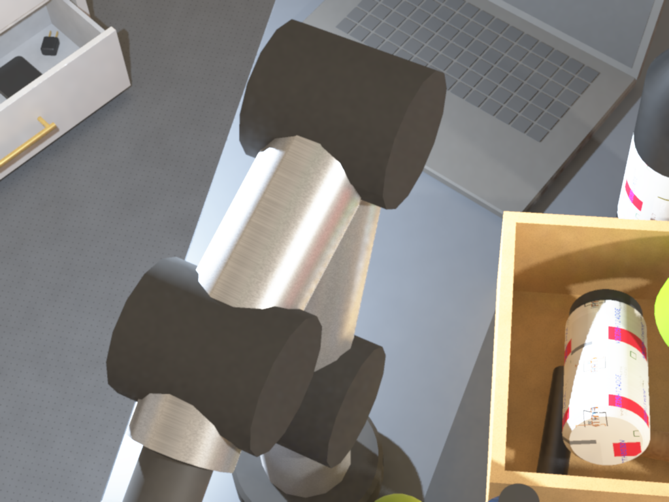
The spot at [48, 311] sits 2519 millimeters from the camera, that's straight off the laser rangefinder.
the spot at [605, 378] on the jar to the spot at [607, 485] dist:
112 millimeters
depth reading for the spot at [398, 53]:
1675 millimeters
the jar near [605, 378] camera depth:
1310 millimeters
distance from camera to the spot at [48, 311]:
2519 millimeters
